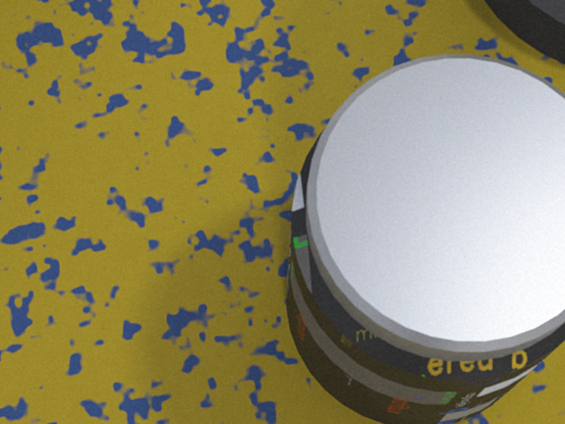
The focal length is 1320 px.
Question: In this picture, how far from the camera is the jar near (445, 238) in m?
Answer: 0.29

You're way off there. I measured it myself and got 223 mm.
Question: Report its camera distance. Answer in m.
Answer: 0.223

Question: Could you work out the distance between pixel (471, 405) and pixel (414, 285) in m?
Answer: 0.056

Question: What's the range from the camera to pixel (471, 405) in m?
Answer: 0.267

